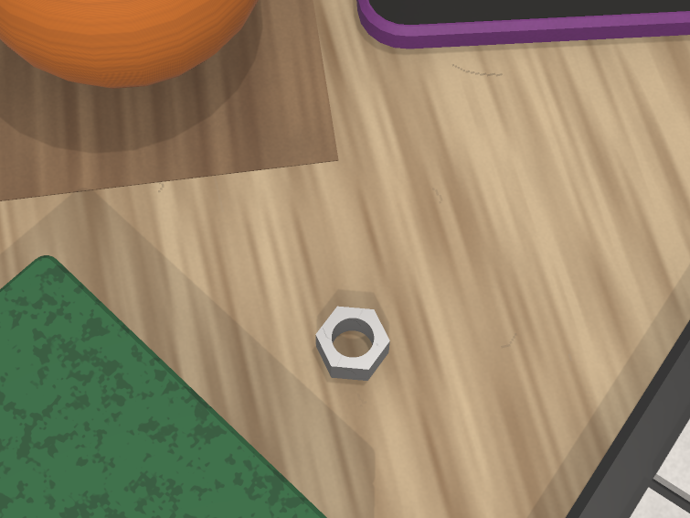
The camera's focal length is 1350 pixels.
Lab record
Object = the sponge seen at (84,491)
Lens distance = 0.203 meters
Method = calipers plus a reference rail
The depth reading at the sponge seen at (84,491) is 0.203 meters.
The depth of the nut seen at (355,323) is 0.241 meters.
